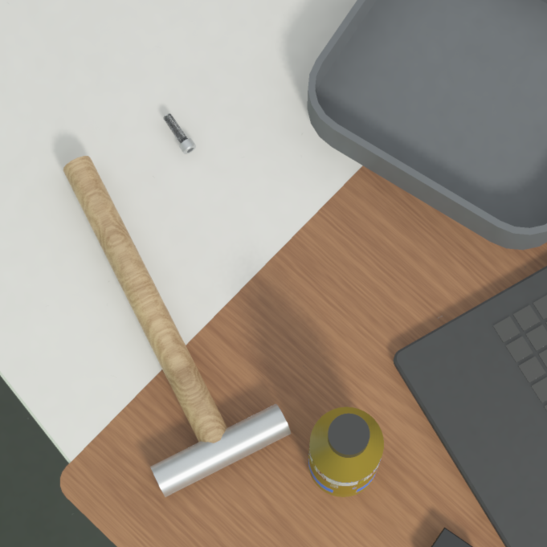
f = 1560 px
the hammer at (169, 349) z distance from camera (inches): 48.5
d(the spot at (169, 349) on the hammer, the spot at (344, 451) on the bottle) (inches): 7.6
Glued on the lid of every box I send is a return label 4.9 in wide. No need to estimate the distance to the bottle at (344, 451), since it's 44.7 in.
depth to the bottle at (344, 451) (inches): 44.7
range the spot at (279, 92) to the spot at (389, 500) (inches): 14.3
